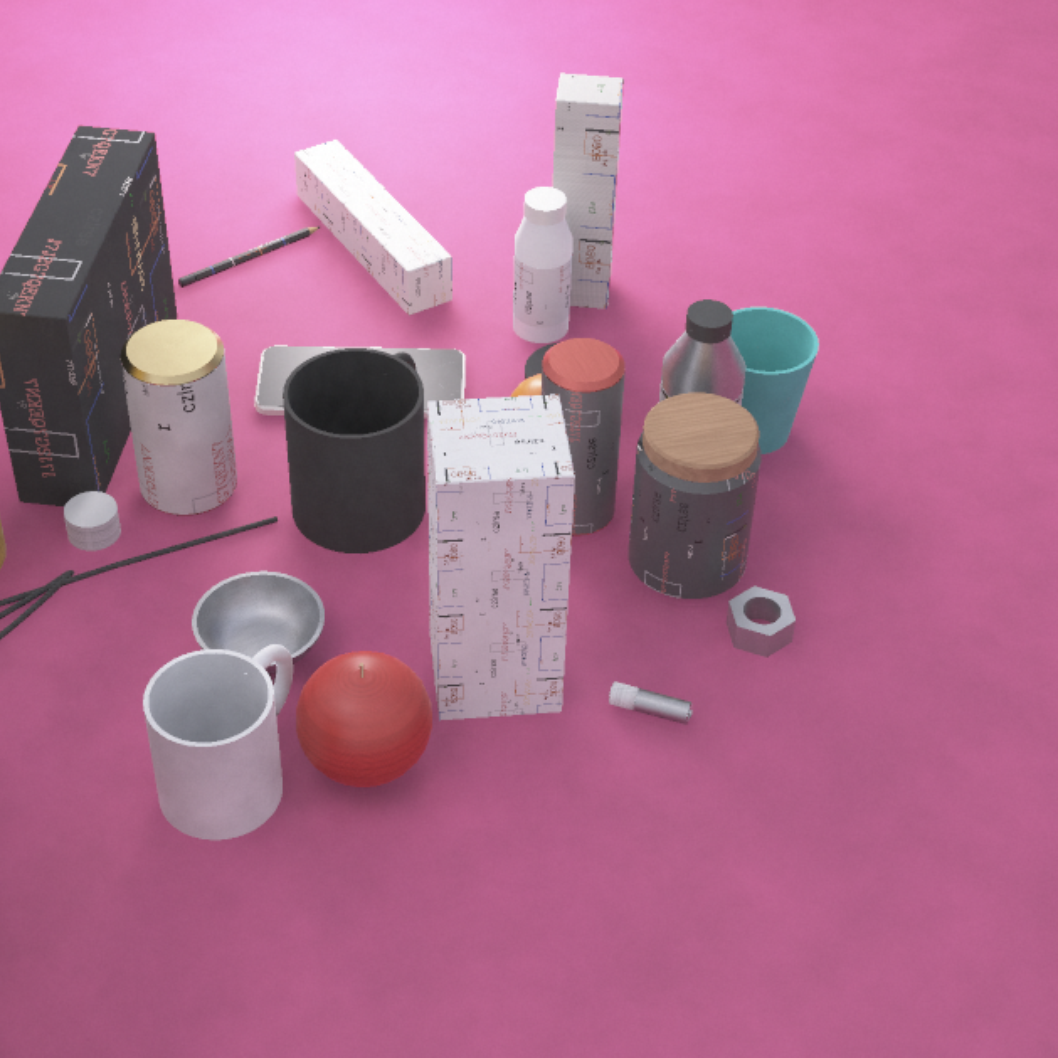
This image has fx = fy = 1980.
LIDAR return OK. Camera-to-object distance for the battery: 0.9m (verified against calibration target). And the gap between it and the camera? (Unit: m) 0.9m
